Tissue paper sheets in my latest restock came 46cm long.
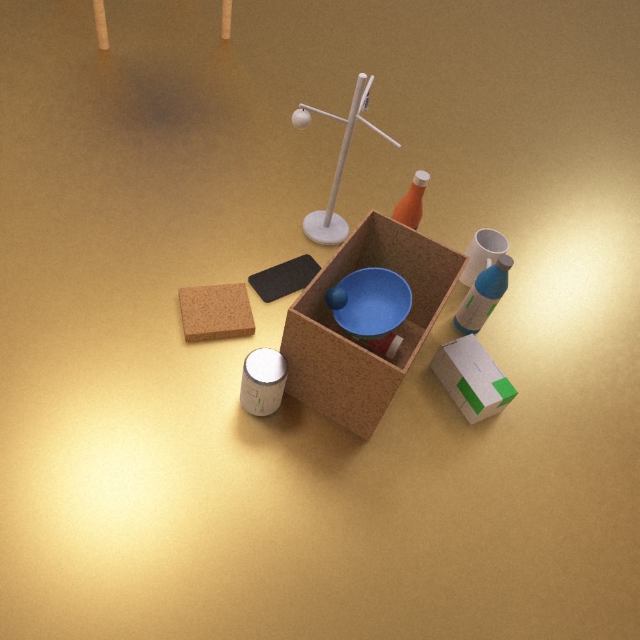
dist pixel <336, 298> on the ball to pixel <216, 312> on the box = 26cm
